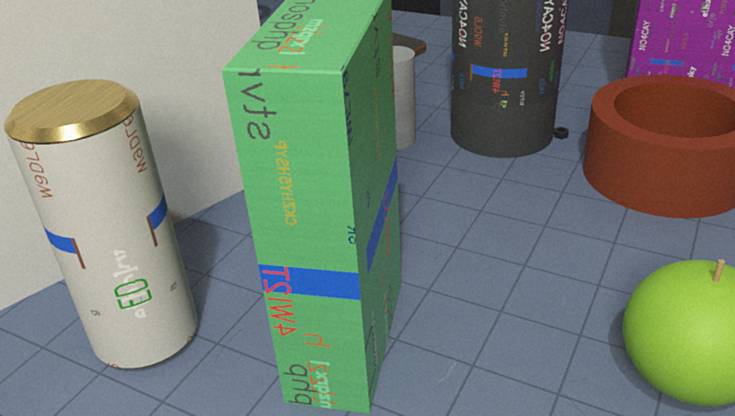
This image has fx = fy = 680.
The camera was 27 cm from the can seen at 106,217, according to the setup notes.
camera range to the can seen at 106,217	27 cm
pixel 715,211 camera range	39.2 cm
